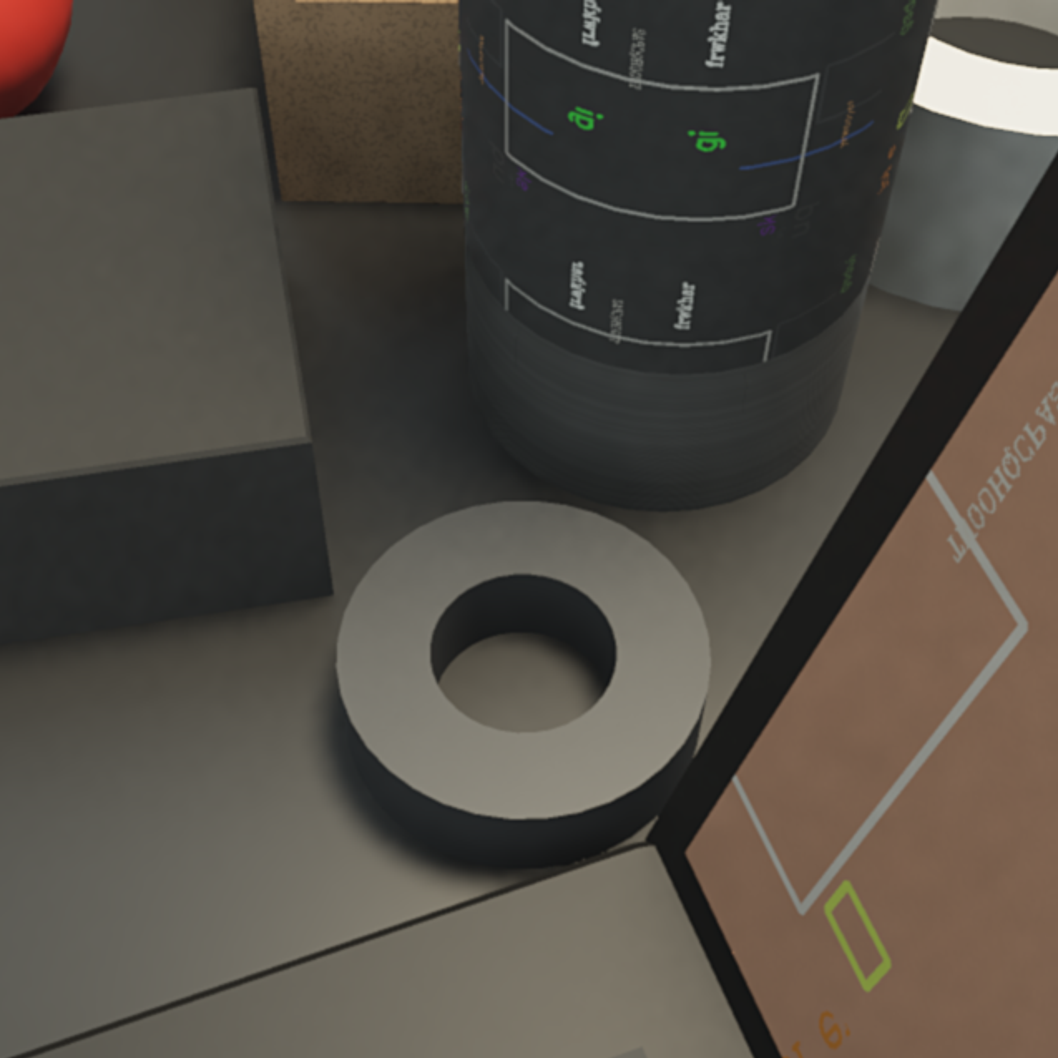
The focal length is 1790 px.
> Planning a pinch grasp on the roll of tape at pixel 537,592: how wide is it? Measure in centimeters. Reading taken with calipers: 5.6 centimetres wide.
5.6 centimeters
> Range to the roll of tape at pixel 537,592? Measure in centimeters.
28.7 centimeters
